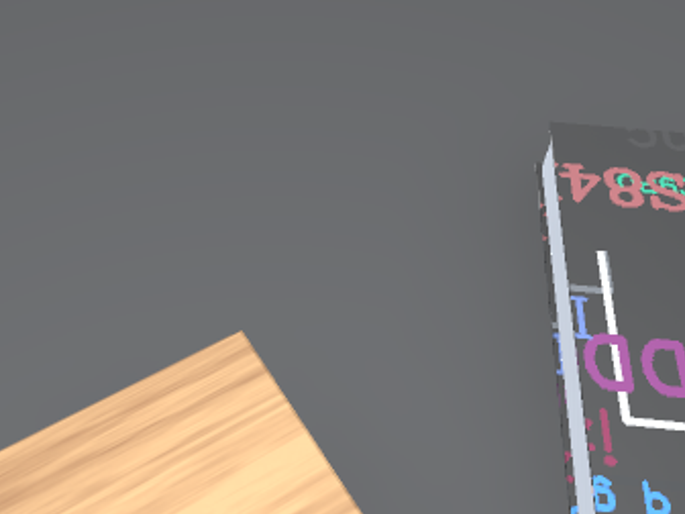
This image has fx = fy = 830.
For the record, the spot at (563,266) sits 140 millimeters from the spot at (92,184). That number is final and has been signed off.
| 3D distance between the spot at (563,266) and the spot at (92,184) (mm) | 140 |
